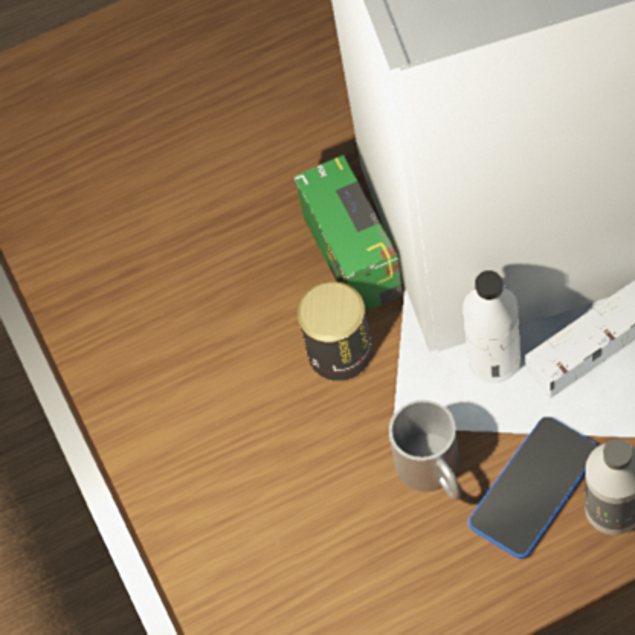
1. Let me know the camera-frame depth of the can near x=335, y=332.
about 2.17 m
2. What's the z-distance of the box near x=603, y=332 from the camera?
about 2.24 m
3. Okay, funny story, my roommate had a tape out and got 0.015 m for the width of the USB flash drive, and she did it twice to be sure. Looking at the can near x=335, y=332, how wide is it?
about 0.07 m
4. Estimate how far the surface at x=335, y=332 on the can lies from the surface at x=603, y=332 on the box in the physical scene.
about 0.3 m
